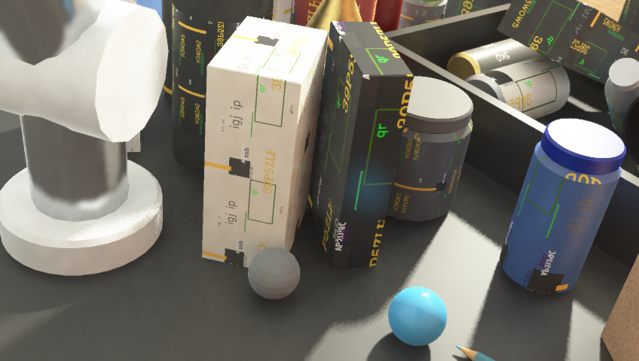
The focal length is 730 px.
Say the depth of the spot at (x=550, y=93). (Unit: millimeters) 789 millimetres
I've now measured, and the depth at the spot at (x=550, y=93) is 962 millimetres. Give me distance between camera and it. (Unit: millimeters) 962 millimetres
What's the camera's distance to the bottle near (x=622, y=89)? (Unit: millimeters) 872 millimetres
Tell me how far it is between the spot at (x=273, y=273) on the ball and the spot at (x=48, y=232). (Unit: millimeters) 209 millimetres
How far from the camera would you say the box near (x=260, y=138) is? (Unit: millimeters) 633 millimetres
